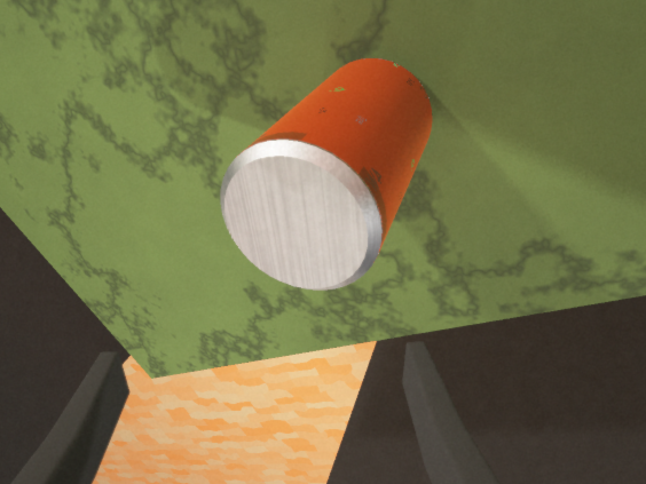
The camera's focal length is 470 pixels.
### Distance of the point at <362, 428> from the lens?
roughly 0.798 metres

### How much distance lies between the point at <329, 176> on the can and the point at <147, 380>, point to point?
roughly 1.989 metres

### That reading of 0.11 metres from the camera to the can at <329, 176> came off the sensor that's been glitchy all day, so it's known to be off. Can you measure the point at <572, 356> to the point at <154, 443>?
roughly 2.082 metres

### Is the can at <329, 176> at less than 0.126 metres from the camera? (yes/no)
no

